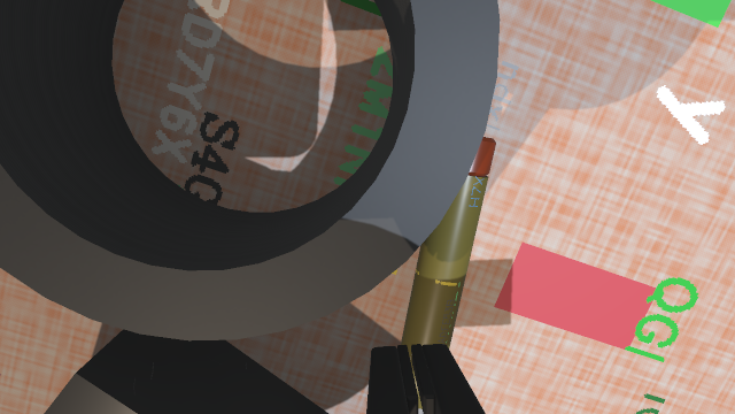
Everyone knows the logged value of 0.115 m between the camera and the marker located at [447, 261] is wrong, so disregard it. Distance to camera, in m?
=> 0.116 m.
